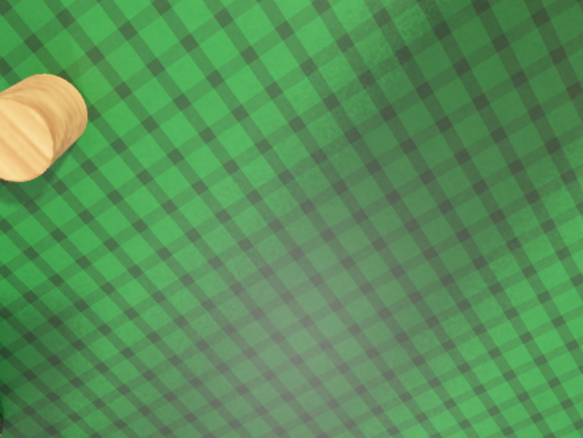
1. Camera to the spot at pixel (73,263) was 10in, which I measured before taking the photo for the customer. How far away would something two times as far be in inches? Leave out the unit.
20
